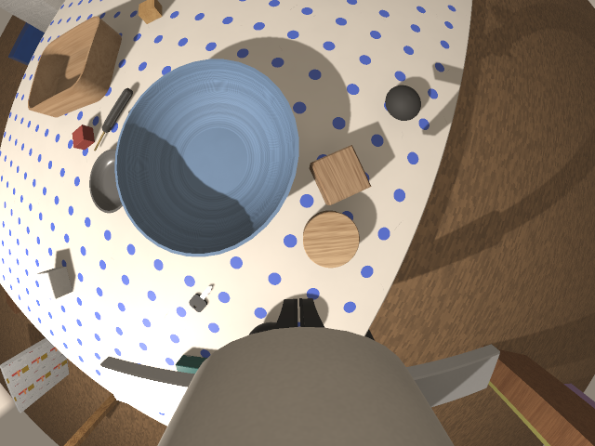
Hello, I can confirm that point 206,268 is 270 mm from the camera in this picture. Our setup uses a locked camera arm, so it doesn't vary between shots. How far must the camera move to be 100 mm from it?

170 mm.

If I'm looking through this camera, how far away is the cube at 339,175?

~217 mm.

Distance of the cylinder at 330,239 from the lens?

~237 mm.

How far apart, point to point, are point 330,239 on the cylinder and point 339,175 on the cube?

~61 mm.

